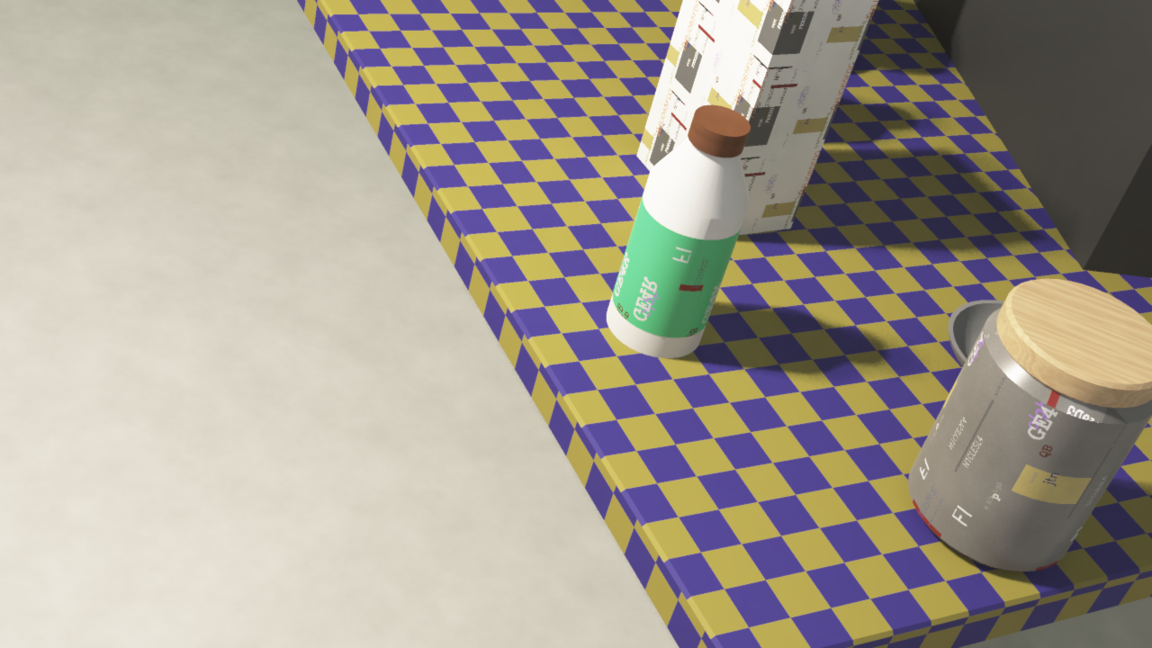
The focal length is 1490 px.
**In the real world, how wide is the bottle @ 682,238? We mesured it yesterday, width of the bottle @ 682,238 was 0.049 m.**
From what you told me, 0.049 m.

